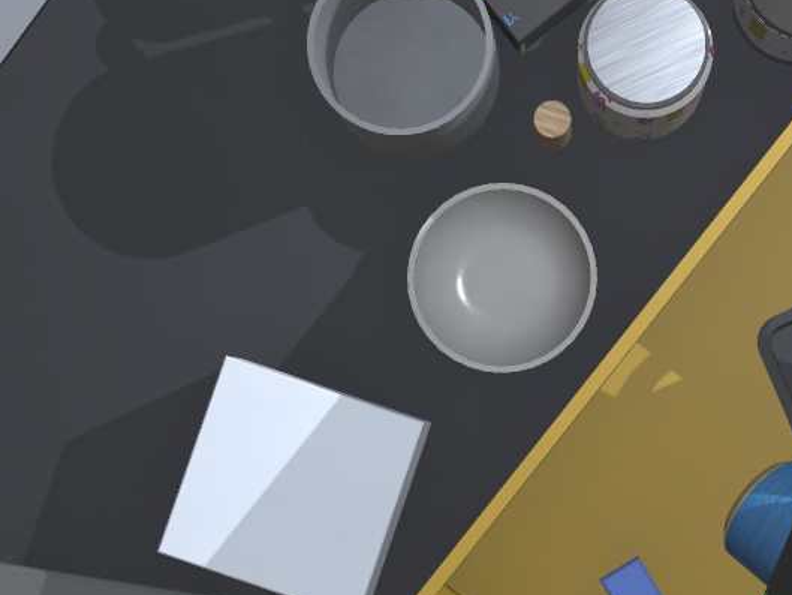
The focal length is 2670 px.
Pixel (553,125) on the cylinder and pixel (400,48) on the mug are 0.3 feet apart.
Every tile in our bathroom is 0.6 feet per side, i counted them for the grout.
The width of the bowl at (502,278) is 0.3 feet.
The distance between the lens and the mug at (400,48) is 4.3 feet.
